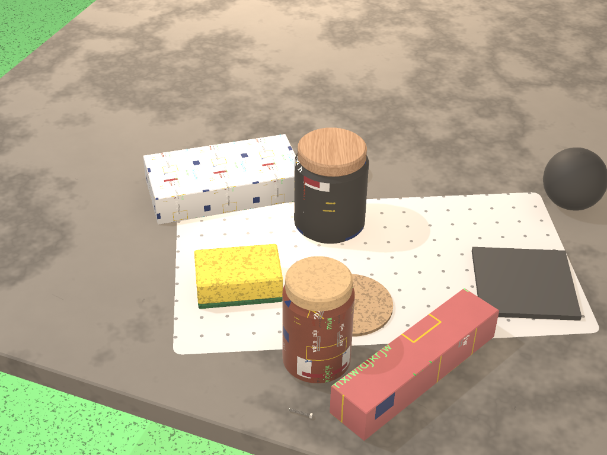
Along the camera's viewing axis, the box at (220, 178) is 108.1 cm out.
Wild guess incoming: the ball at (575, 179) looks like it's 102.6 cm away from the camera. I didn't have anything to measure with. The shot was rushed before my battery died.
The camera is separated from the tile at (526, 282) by 99.8 cm.
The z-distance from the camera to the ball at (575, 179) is 105.4 cm.
